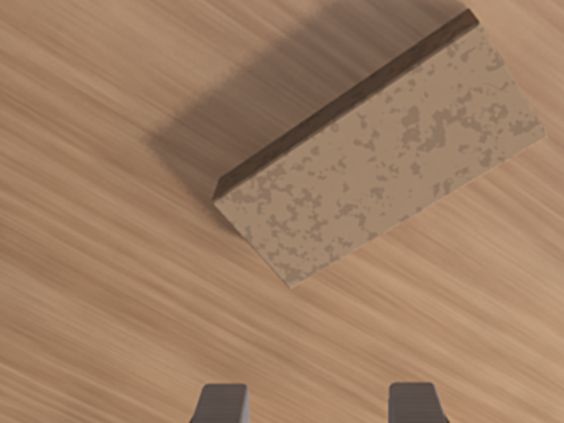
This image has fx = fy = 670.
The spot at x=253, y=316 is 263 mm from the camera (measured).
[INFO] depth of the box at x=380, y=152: 204 mm
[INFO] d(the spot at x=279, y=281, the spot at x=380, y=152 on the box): 74 mm
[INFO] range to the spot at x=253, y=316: 263 mm
